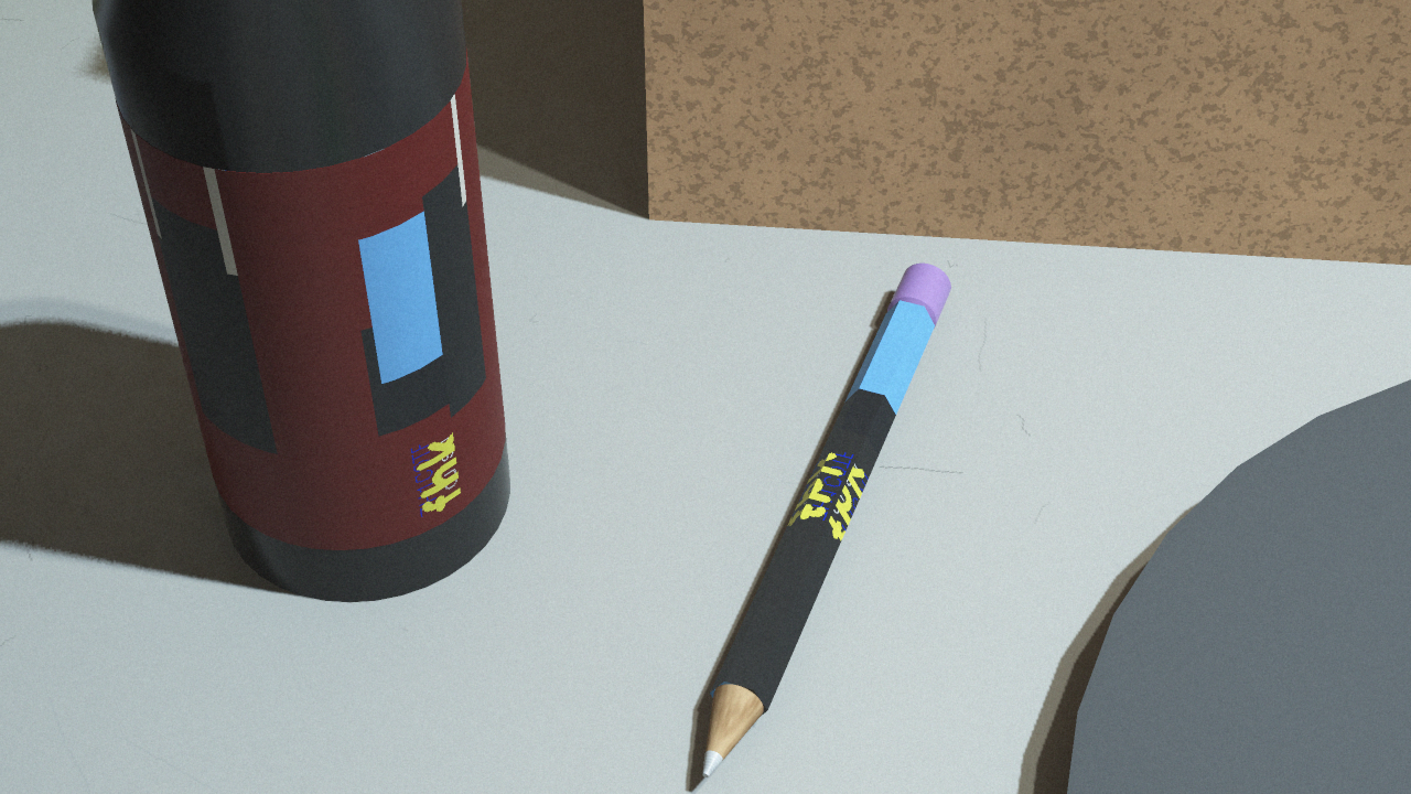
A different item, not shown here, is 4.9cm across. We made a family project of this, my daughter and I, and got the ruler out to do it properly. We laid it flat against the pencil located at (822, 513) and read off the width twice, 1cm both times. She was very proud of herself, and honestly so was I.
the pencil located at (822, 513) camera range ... 36.4cm
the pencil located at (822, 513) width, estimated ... 1cm
